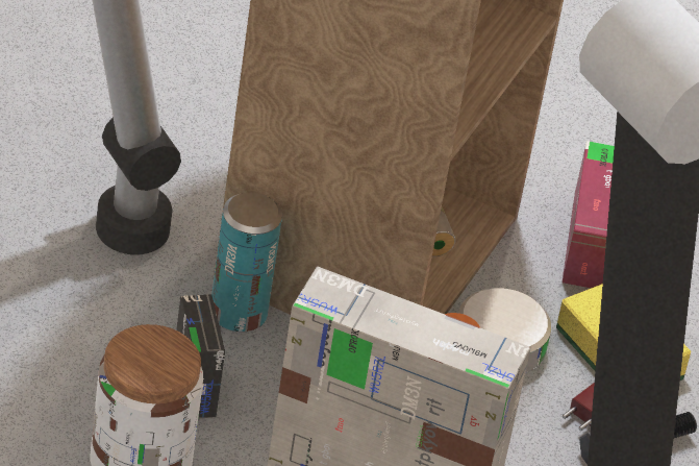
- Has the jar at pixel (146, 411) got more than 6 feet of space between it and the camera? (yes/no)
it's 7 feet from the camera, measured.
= Yes.
